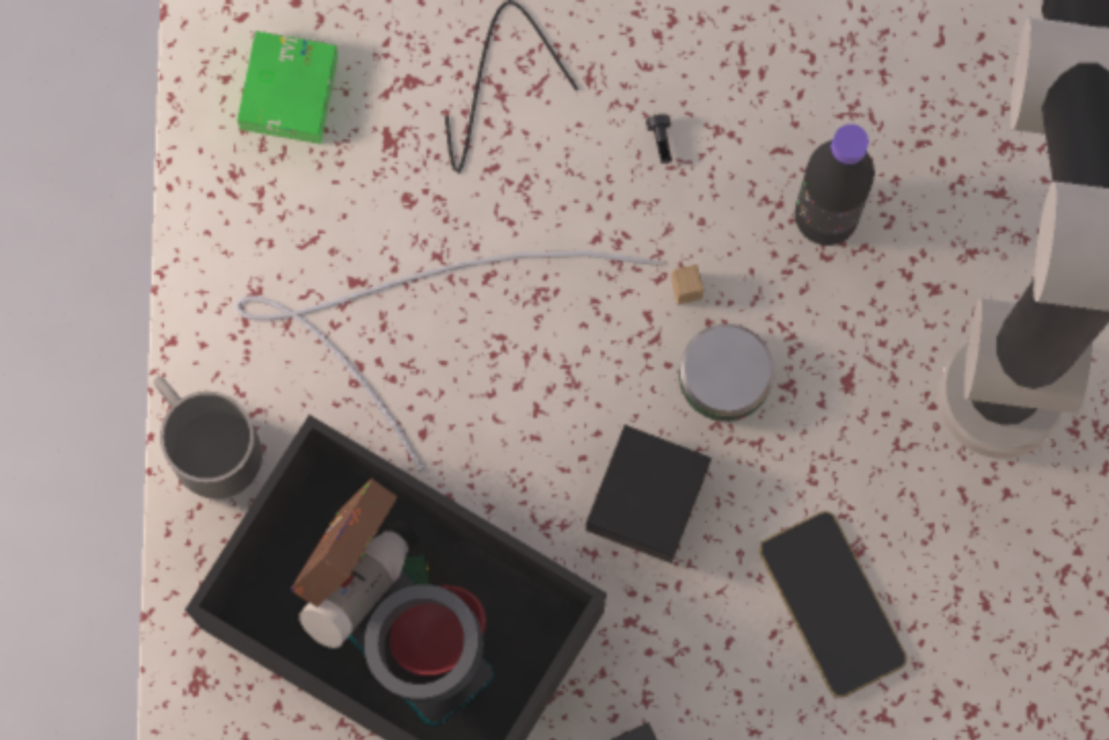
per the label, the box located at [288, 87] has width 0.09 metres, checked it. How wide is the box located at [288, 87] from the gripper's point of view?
0.09 metres.
